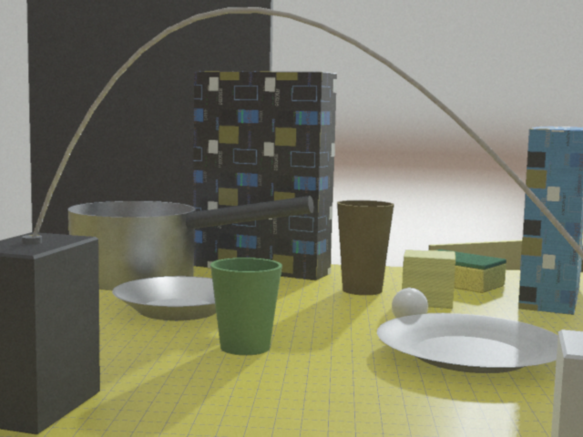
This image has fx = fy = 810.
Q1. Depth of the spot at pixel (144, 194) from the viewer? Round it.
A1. 283 centimetres

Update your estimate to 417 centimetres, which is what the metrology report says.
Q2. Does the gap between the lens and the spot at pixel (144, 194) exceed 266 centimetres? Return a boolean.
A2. True

